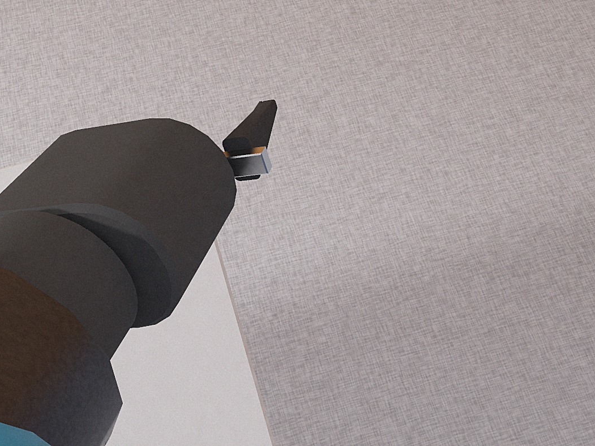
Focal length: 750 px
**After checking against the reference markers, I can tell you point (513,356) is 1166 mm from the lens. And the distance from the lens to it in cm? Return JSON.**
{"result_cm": 116.6}

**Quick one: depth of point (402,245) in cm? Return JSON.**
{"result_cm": 123.2}

